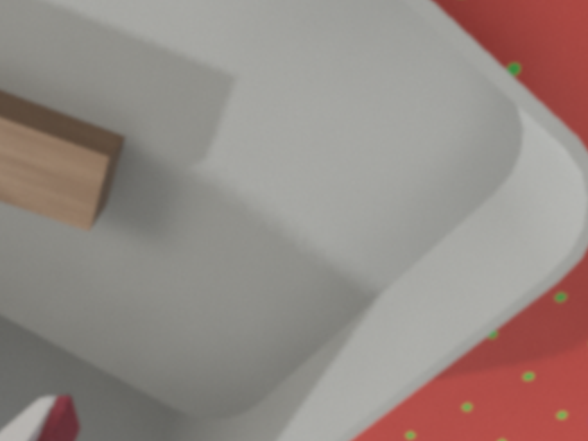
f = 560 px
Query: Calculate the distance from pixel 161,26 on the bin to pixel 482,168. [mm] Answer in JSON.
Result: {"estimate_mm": 127}
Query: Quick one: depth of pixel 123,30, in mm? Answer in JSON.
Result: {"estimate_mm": 189}
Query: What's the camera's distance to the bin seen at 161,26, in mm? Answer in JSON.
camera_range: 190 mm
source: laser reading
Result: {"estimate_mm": 190}
